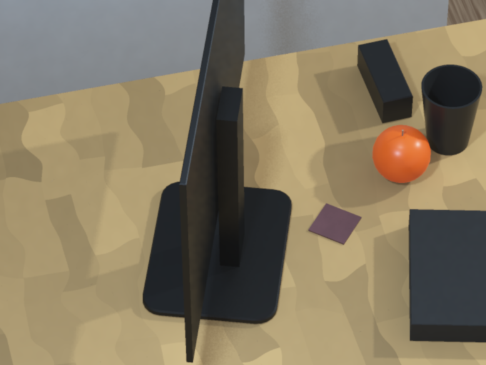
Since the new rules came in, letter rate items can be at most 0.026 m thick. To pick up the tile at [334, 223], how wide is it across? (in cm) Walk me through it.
Depth ≈ 333.7 cm
Opposite edges: (317, 217), (352, 230)
Span in pixels = √((352 - 317)² + (230 - 217)²) = 37 px
Focal length ≈ 2590 px
Real span = depth · span in pixels / focal length = 333.7 · 37 / 2590 = 4.8 cm
